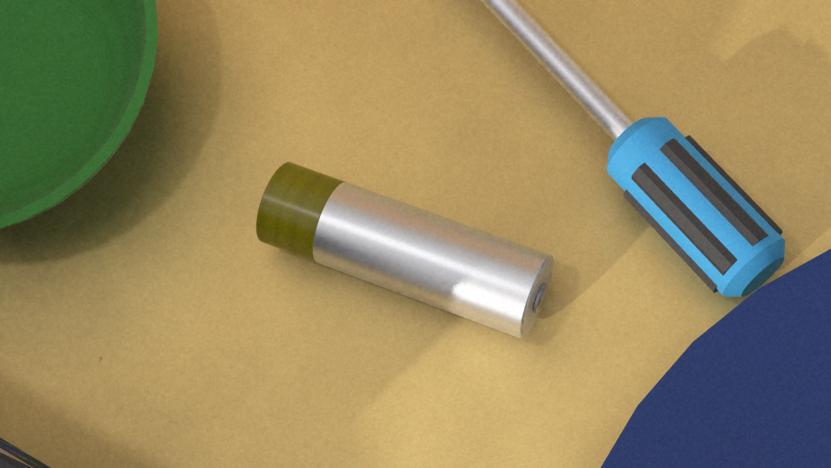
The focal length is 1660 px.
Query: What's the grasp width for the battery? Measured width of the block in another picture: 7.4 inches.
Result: Looks like 0.8 inches.
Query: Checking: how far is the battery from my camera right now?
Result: 15.4 inches, roughly.
